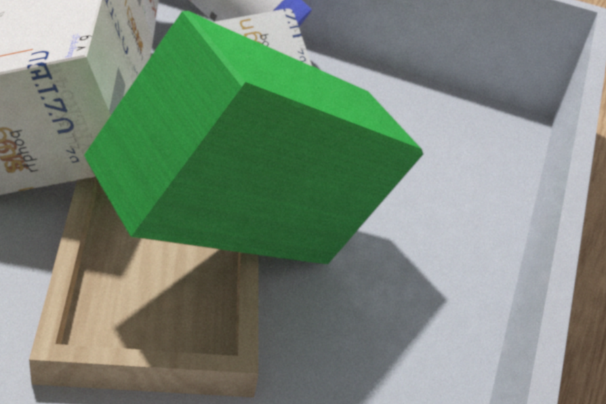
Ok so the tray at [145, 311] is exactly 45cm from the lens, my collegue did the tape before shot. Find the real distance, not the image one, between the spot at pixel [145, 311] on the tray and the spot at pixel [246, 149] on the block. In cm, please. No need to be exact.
12
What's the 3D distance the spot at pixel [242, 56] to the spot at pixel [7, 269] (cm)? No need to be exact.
19
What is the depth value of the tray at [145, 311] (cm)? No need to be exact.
45
